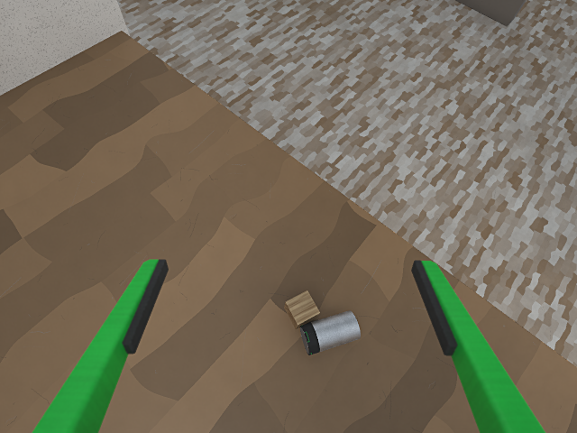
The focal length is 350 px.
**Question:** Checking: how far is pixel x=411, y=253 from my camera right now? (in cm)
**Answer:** 46.4

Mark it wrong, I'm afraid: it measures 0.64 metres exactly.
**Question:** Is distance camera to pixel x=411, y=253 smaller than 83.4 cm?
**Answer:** yes

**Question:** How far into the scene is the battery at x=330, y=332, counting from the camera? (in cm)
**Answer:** 52.3

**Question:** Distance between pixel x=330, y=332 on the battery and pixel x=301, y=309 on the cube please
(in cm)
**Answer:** 5.5

